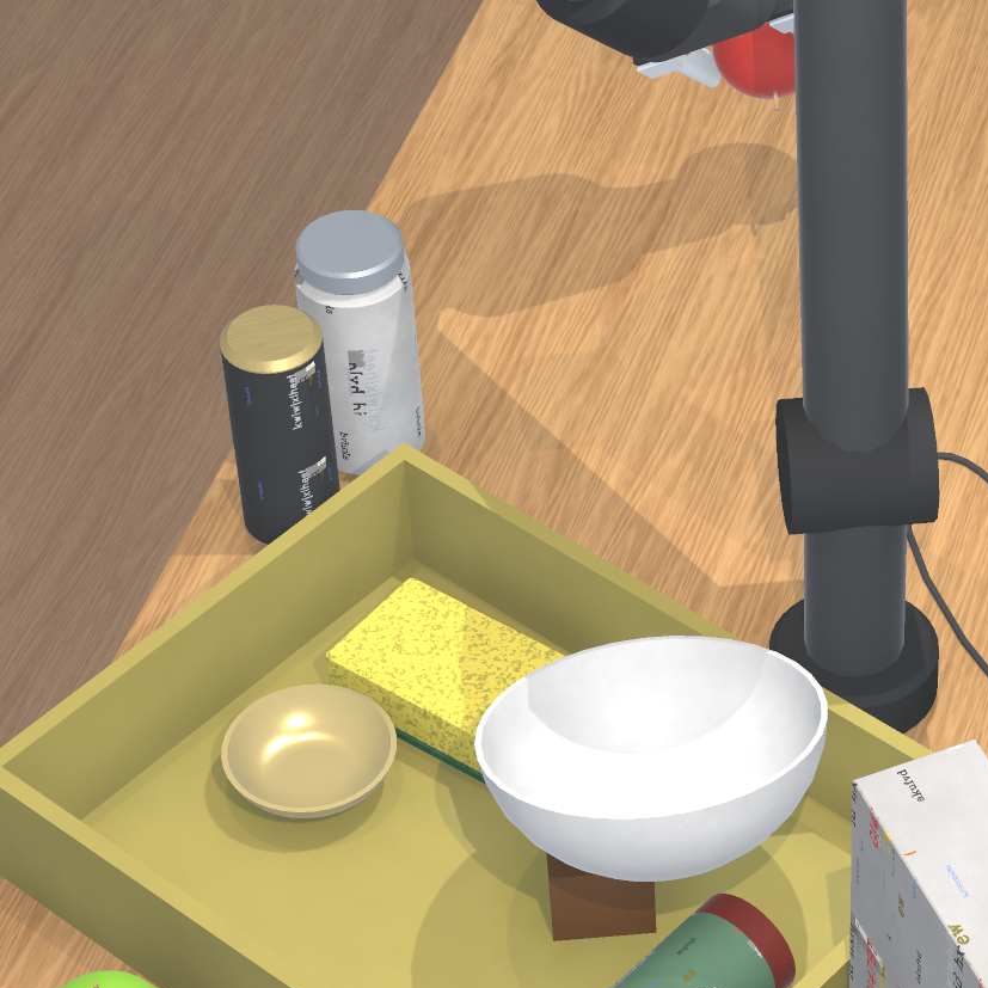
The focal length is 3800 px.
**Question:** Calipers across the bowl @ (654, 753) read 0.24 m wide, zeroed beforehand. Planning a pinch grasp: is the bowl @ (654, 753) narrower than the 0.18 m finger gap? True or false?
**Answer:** False

